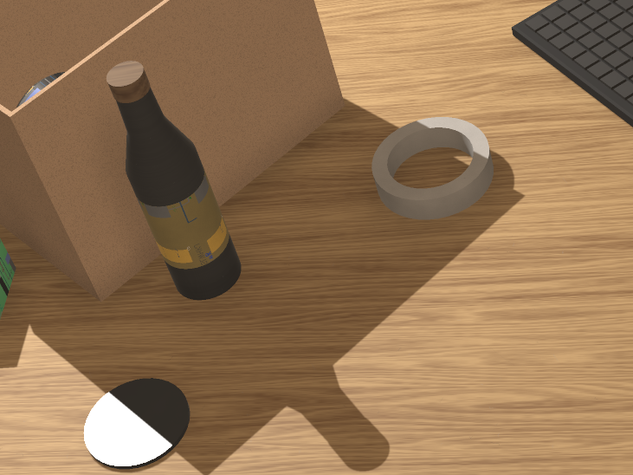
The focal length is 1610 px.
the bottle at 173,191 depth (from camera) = 128.4 cm
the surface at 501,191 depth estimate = 137.9 cm
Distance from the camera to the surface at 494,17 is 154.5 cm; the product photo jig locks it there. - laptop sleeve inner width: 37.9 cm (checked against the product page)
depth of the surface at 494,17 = 154.5 cm
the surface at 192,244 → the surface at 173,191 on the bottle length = 6.2 cm
